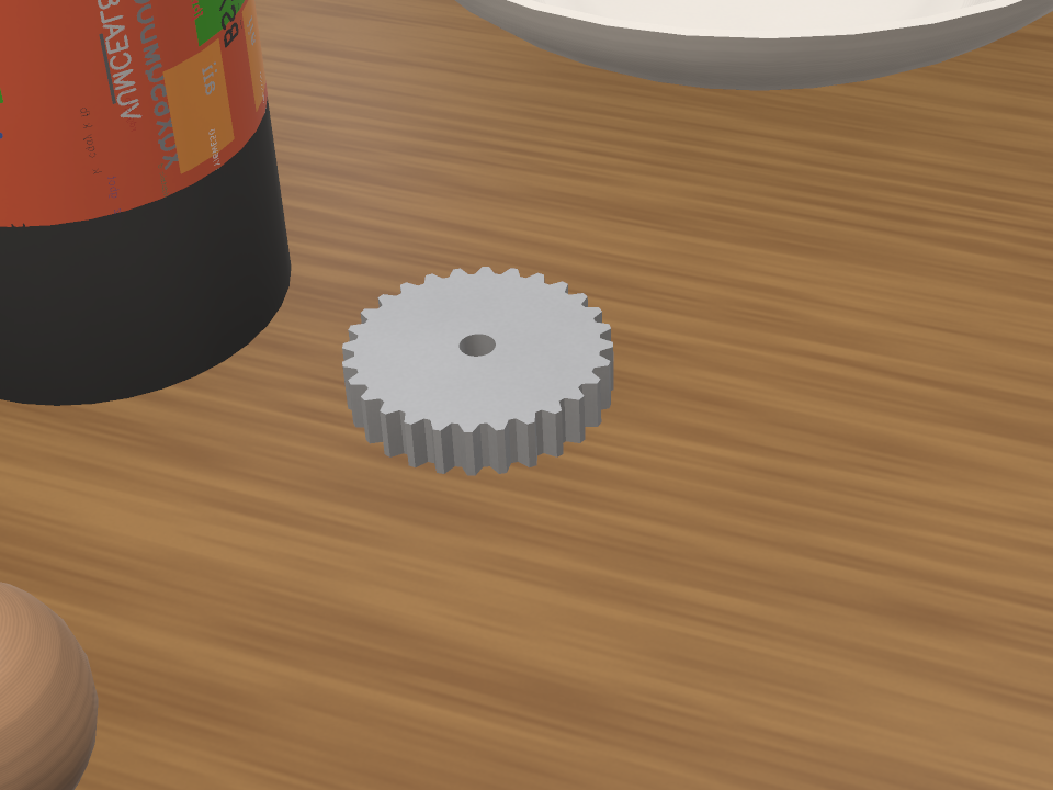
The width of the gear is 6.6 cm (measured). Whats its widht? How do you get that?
Physical span ≈ 6.6 cm (as stated)
No estimate is needed, so the answer is 6.6 cm.
